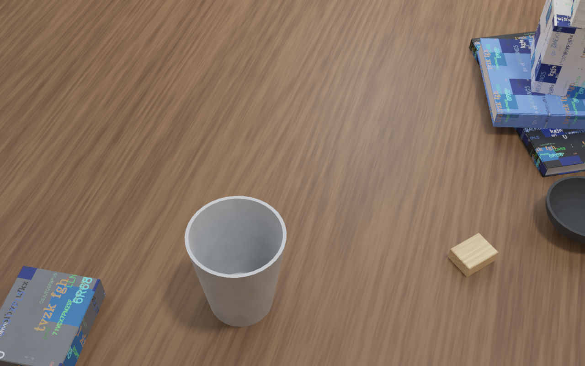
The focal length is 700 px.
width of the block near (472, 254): 4.1cm.
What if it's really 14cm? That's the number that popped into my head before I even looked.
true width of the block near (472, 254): 4.1cm.
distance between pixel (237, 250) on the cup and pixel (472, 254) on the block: 23.2cm.
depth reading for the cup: 66.7cm.
